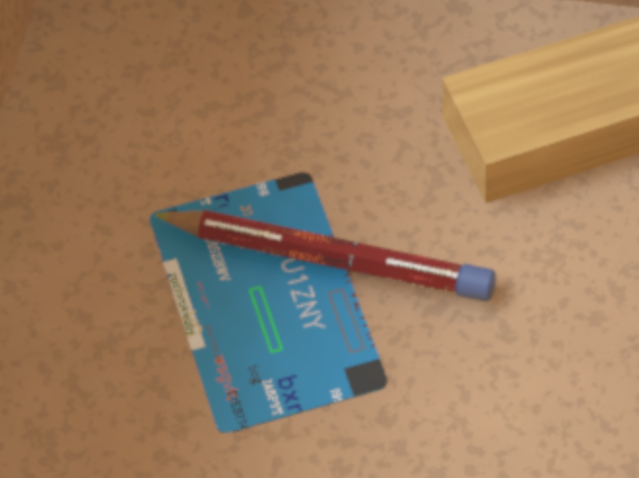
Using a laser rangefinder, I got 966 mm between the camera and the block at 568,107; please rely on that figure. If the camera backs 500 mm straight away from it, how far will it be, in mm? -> Going by the figure you gave, it's 1466 mm.
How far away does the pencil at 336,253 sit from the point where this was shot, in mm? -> It's 949 mm away.
